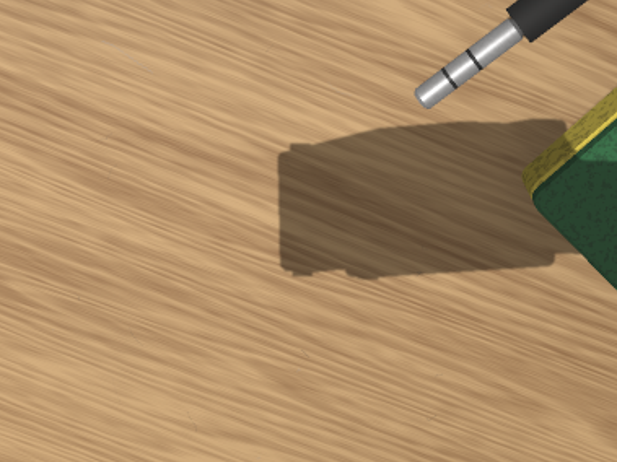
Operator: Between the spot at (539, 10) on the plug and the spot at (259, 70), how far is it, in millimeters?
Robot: 72
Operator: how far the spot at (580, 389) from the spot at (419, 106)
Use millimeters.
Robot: 98
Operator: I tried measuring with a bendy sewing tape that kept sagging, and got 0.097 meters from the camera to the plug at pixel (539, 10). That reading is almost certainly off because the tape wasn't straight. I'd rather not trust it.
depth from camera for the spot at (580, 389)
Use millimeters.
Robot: 276
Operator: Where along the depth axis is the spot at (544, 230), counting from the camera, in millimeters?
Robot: 259
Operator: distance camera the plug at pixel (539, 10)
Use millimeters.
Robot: 229
